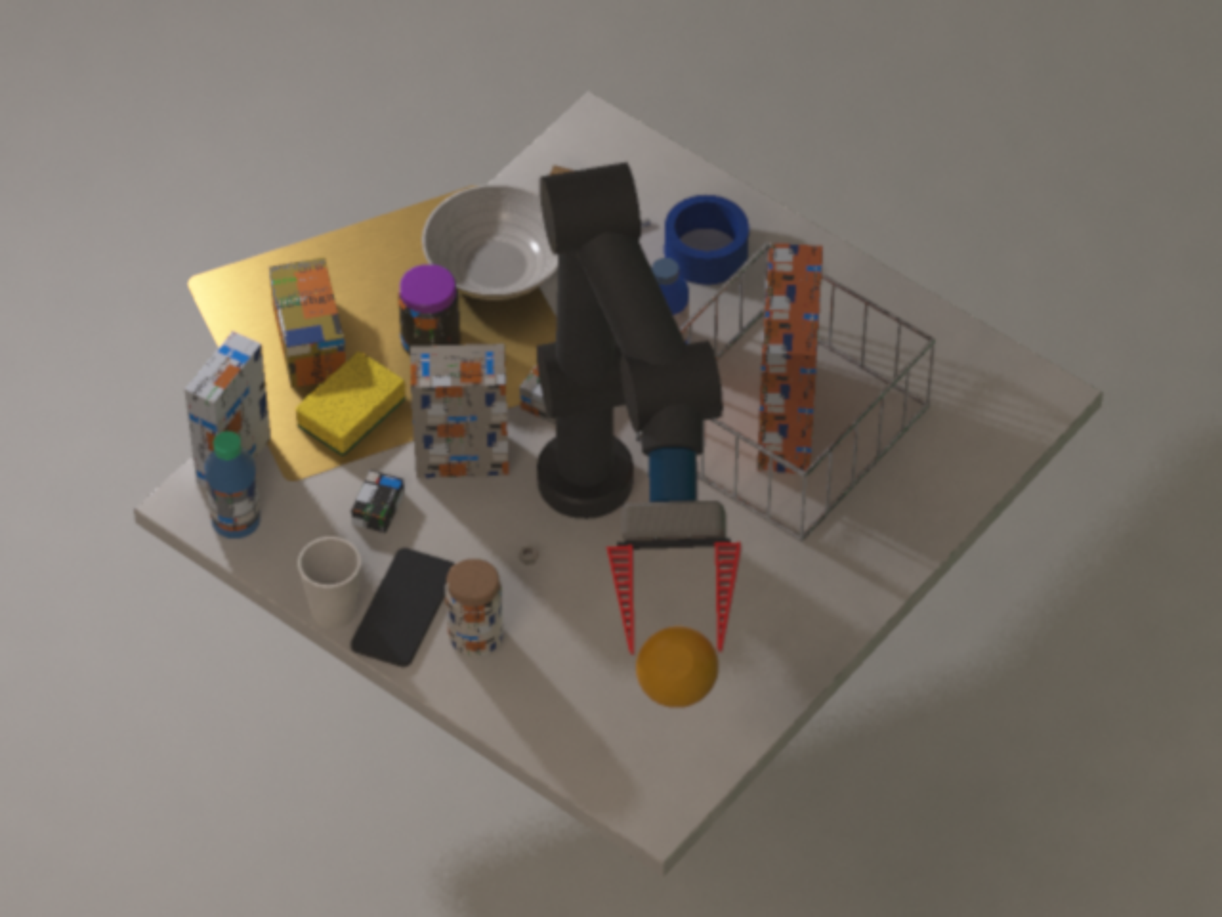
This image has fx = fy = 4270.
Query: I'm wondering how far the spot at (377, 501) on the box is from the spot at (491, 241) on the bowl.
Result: ~0.42 metres
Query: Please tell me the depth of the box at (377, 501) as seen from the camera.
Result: ~4.76 metres
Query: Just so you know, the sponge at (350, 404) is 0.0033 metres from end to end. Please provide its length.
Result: About 0.12 metres, going by the photo. Is 0.0033 metres a typo?
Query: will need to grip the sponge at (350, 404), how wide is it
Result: ~0.08 metres
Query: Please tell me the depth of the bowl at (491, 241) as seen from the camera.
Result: ~5.02 metres
